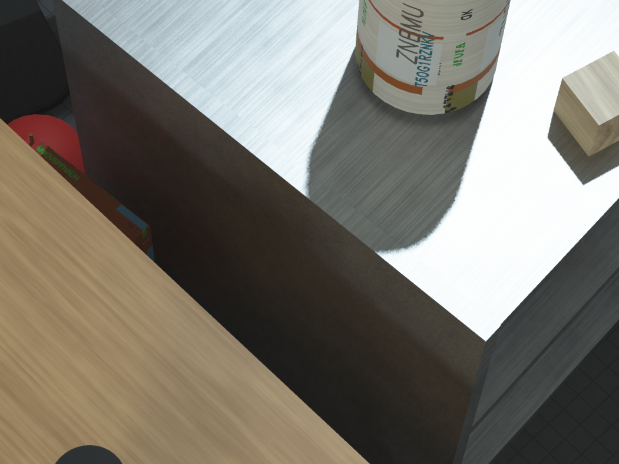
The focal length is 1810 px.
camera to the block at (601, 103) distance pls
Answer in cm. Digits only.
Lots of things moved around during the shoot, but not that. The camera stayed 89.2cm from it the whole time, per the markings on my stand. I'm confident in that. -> 89.2
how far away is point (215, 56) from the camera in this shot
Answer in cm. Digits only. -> 93.7
